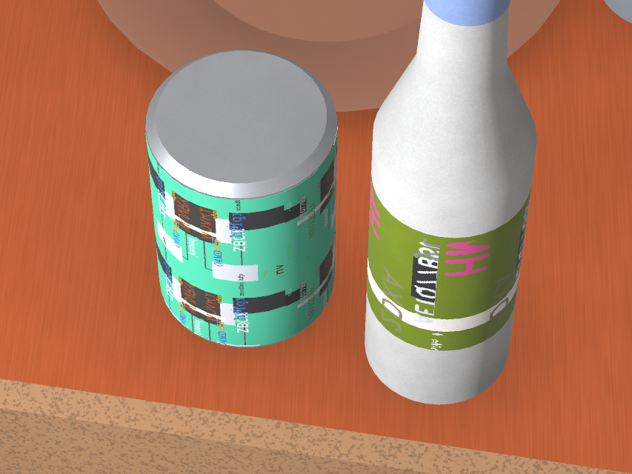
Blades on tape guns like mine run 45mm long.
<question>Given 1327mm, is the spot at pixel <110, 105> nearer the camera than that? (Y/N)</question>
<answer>Y</answer>
